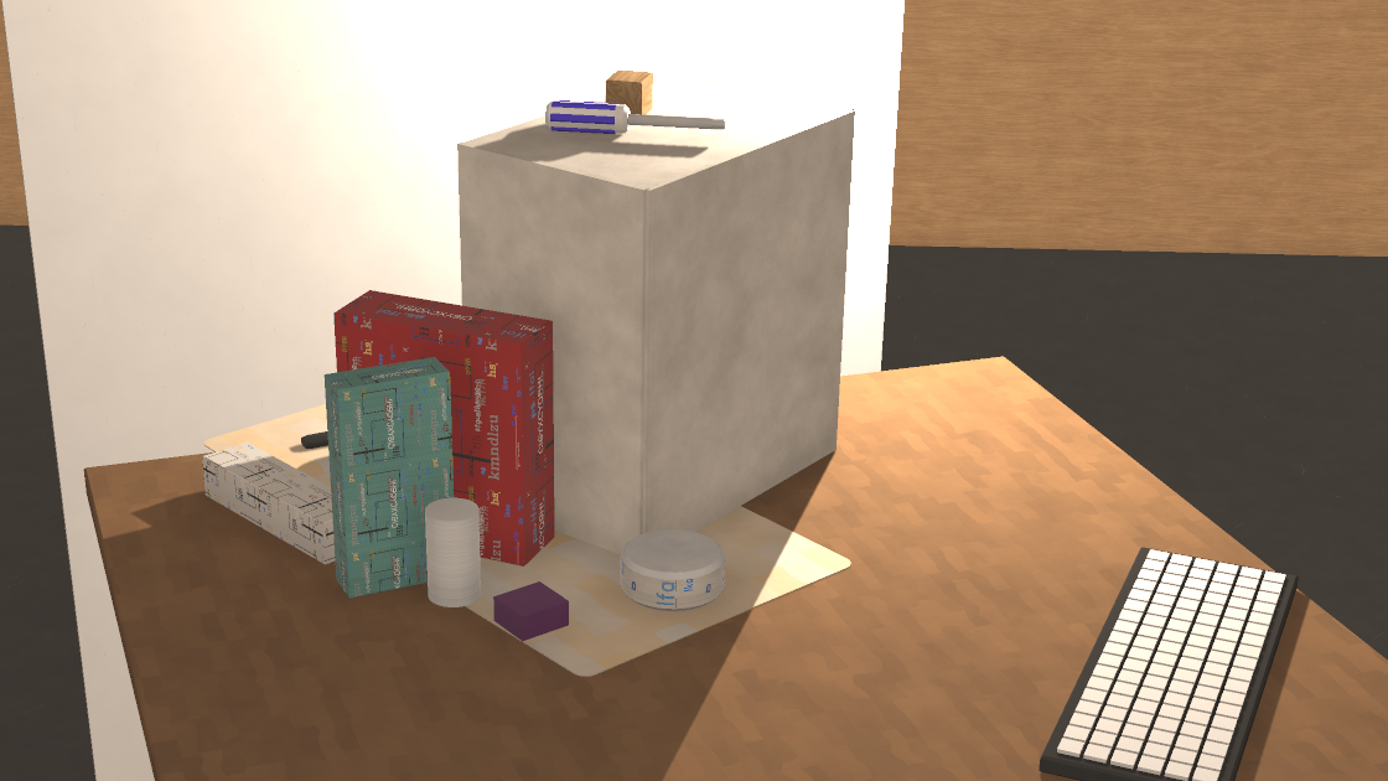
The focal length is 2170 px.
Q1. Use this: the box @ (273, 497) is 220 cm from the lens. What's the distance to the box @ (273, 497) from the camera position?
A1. That's 220 cm.

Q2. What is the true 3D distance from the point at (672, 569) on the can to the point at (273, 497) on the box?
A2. Straight line: 43 cm.

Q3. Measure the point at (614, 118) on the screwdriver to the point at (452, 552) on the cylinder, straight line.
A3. Straight line: 46 cm.

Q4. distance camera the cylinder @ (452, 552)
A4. 206 cm.

